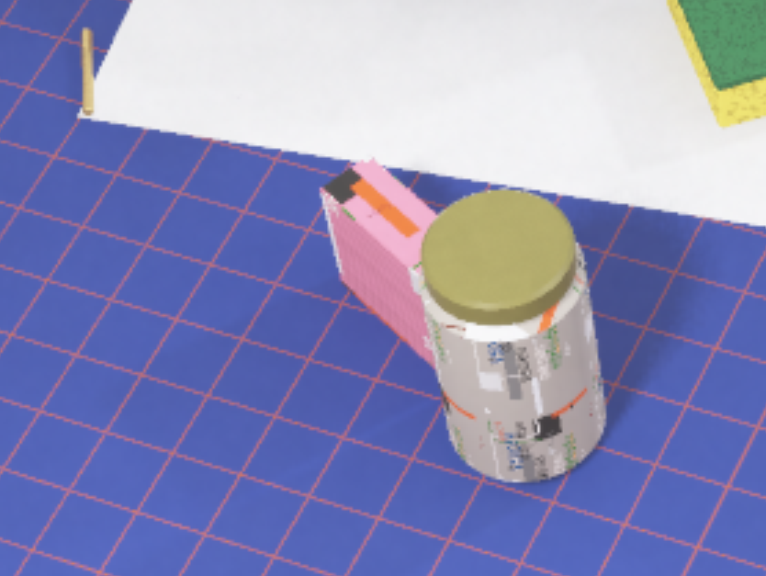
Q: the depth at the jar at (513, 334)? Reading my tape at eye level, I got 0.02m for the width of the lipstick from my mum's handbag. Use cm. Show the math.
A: True size ~ 6.8 cm
Edges: (435, 351), (591, 320)
Size in pixels = sqrt((591 - 435)**2 + (351 - 320)**2) = 159 px
Focal length ~ 3370 px
Distance = focal length * true size / size in pixels = 3370 * 6.8 / 159 = 144.1 cm
